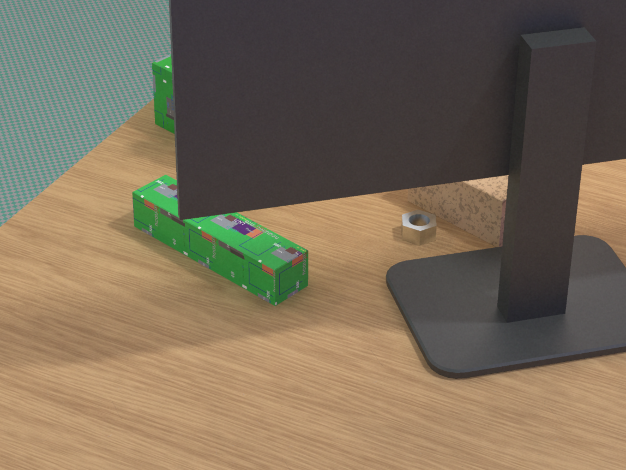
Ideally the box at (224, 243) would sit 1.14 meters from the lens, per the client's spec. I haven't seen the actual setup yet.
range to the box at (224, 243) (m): 1.53
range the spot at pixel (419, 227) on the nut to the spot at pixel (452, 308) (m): 0.12
